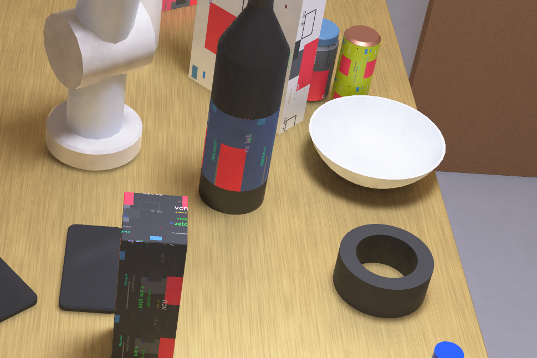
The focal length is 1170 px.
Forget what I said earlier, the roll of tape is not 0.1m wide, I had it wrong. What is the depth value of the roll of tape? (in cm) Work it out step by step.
Real size: about 11.2 cm
Opposite edges: (336, 259), (429, 282)
Apparent size = sqrt((429 - 336)^2 + (282 - 259)^2) = 96 px
Distance from the camera = focal length * real size / apparent size = 1170 * 11.2 / 96 = 136.5 cm
